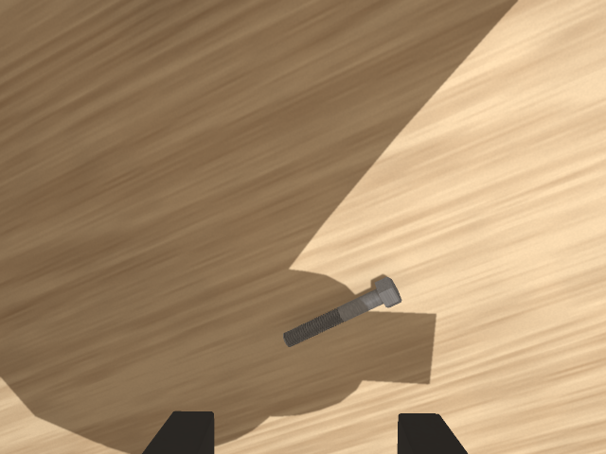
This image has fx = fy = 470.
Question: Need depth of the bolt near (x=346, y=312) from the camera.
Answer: I'd say 16.5 centimeters.

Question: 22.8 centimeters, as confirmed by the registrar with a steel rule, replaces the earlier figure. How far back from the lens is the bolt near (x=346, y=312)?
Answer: It's 22.8 centimeters away.

